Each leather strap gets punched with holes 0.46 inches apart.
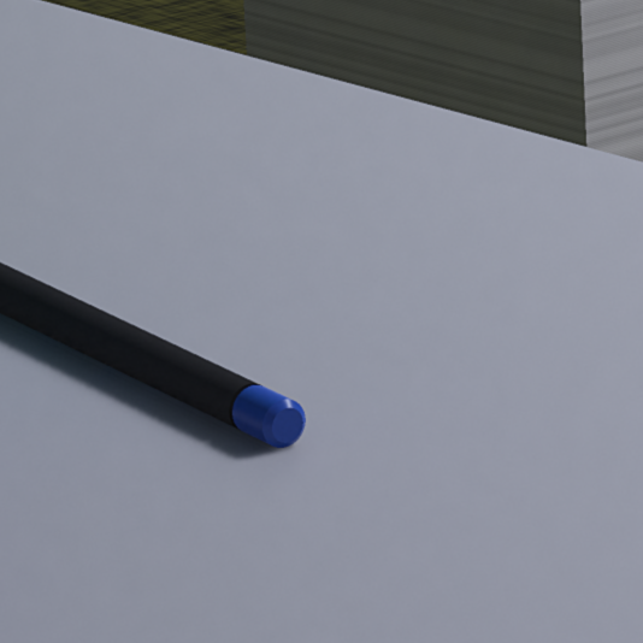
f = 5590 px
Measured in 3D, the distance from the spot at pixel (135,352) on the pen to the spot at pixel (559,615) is 4.7 inches.
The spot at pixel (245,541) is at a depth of 29.8 inches.
